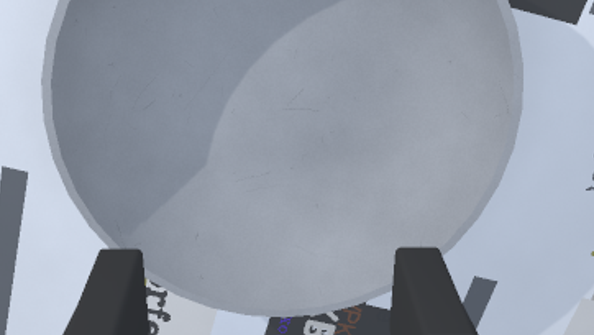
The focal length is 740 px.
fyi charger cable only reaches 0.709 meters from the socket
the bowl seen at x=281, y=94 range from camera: 0.267 meters
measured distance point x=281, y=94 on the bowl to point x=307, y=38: 0.022 meters
